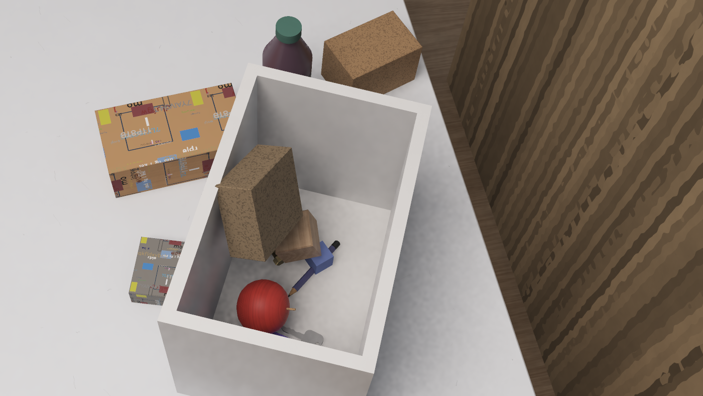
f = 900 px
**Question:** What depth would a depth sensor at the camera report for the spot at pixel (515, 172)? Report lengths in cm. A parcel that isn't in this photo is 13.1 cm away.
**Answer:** 193.4

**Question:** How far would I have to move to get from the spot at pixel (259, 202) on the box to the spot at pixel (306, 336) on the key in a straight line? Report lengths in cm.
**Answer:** 22.4

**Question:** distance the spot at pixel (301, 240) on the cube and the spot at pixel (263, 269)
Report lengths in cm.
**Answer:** 8

